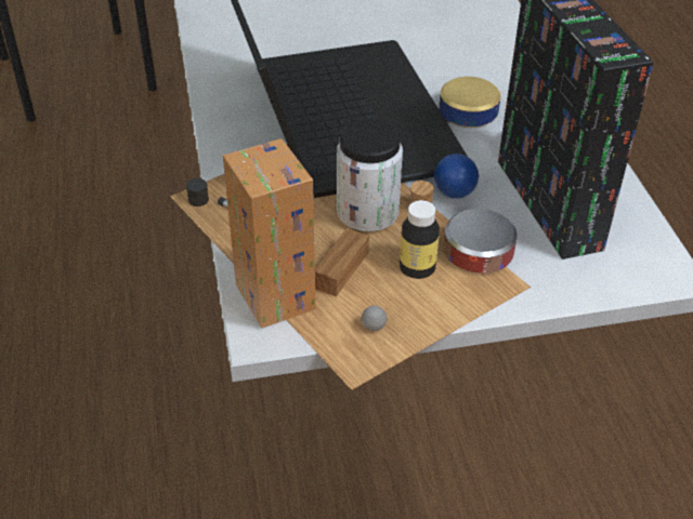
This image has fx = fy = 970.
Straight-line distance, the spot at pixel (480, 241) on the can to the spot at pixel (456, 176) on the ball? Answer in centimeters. 11.1cm
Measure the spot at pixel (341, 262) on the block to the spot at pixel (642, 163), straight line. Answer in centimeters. 190.1cm
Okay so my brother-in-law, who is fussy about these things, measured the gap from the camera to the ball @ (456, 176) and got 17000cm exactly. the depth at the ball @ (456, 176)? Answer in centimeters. Roughly 120.3cm. The 17000cm figure must have the wrong number or unit.
